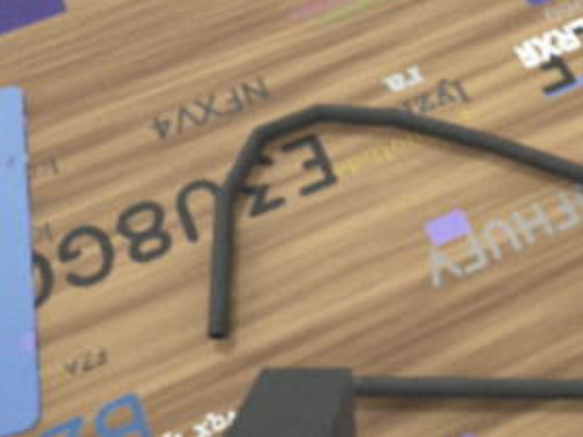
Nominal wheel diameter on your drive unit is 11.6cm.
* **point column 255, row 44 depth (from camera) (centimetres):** 18.7
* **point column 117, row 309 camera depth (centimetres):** 16.2
